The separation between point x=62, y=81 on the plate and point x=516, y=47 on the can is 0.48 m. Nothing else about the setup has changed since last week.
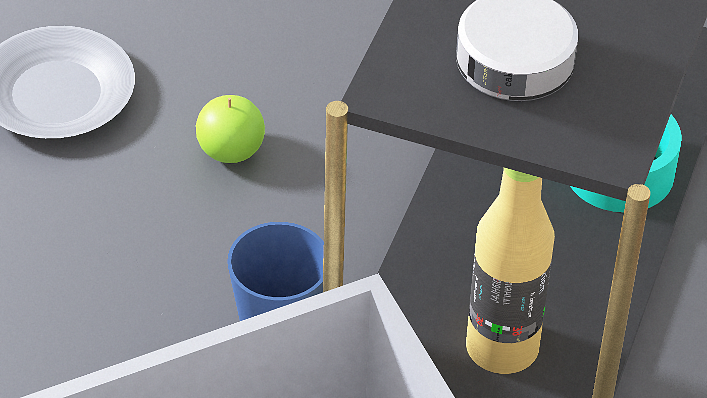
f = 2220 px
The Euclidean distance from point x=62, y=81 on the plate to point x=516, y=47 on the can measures 0.48 m.
